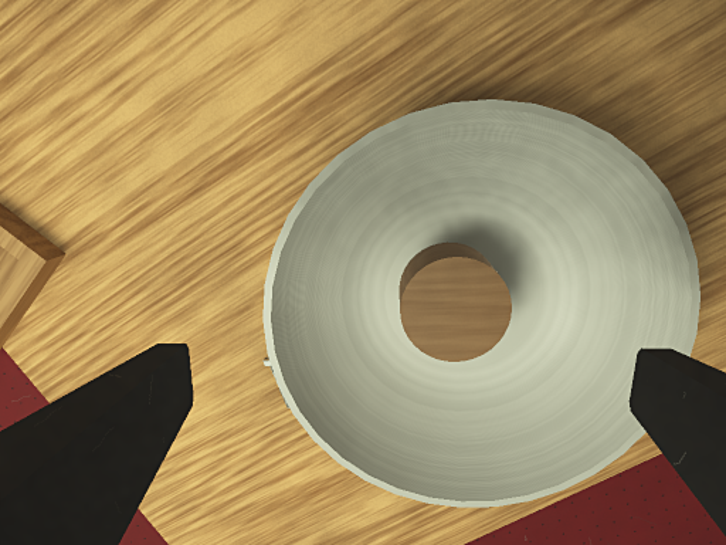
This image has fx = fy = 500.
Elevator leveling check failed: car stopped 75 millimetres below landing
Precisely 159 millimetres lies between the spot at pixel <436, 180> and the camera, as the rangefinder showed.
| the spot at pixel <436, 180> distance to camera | 159 millimetres. |
